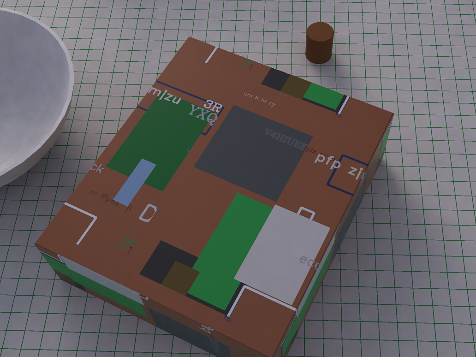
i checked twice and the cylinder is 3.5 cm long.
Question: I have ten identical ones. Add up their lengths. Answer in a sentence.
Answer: That comes to 35 cm.

